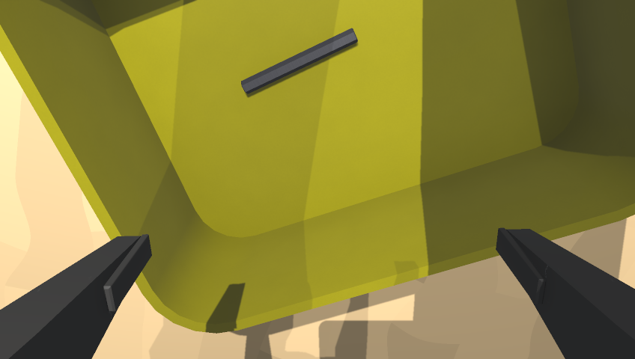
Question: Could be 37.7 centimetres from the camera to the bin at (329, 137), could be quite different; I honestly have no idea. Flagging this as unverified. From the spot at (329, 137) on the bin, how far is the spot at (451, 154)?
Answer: approximately 7.2 centimetres

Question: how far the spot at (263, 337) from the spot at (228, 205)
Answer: approximately 10.4 centimetres

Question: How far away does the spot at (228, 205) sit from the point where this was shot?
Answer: approximately 29.1 centimetres

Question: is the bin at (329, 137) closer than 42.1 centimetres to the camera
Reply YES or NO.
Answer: YES

